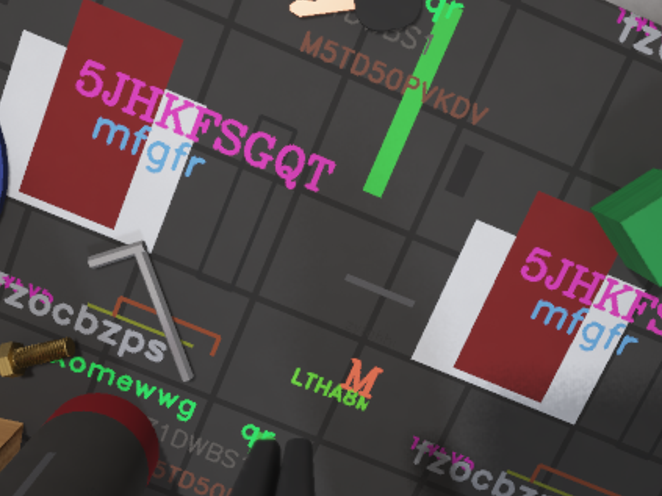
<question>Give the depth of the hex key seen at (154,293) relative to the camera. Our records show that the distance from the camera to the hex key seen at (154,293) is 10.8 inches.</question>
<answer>10.8 inches</answer>
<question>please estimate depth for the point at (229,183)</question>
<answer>10.5 inches</answer>
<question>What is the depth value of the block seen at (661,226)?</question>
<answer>9.4 inches</answer>
